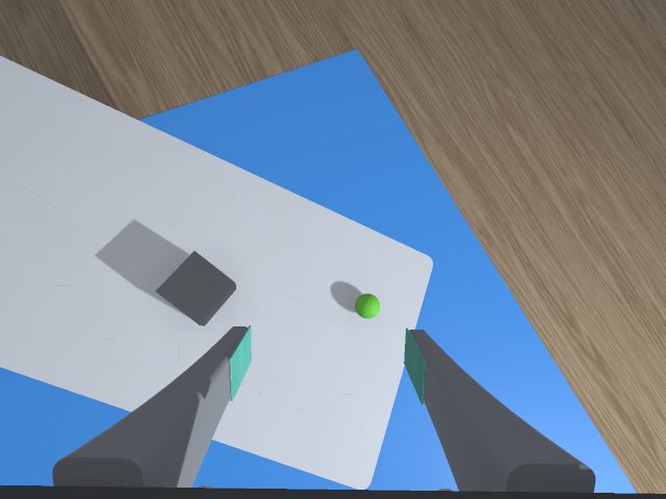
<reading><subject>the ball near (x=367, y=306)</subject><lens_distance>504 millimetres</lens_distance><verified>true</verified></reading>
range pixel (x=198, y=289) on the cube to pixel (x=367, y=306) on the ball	235 millimetres
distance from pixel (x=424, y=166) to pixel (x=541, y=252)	1674 millimetres
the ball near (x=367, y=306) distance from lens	504 millimetres
